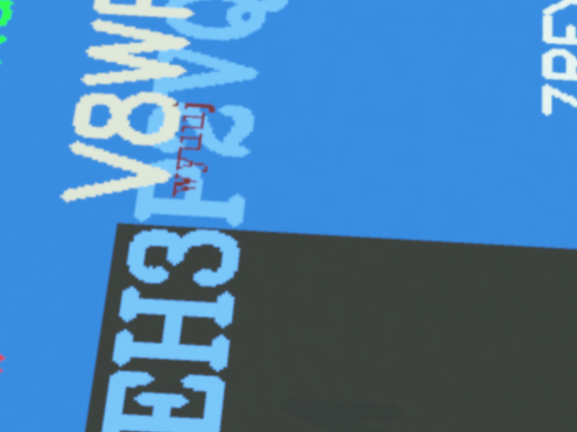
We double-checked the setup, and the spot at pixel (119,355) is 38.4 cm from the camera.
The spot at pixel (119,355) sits 38.4 cm from the camera.
